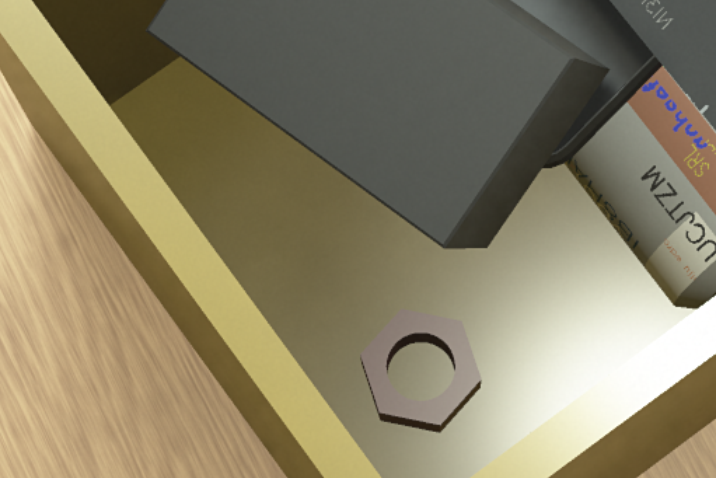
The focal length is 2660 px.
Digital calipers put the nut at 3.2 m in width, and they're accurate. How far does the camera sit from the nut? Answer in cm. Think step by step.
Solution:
3.2 m can't be right, so I'll go by the picture.
Physical size ~ 3.2 cm
Opposite edges: (371, 387), (473, 353)
Size in pixels = sqrt((473 - 371)**2 + (387 - 353)**2) = 108 px
Depth = focal length * physical size / size in pixels = 2660 * 3.2 / 108 = 78.8 cm
